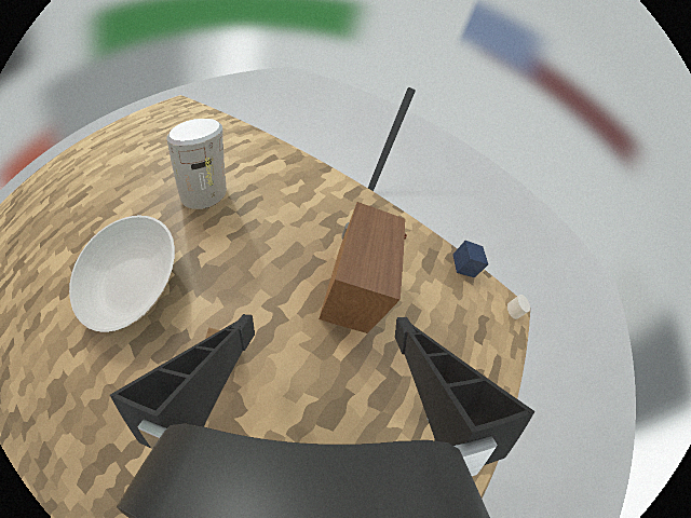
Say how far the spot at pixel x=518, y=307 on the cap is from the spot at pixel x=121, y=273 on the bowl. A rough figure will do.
Roughly 0.55 m.

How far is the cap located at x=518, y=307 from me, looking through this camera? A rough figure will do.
Close to 0.31 m.

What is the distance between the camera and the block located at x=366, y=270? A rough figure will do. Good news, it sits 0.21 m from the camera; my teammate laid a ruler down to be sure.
That's given as 0.21 m.

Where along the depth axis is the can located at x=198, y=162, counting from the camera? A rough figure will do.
Depth: 0.25 m.

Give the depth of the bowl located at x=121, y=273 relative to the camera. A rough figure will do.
That's 0.21 m.

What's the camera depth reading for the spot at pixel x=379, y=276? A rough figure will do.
That's 0.21 m.

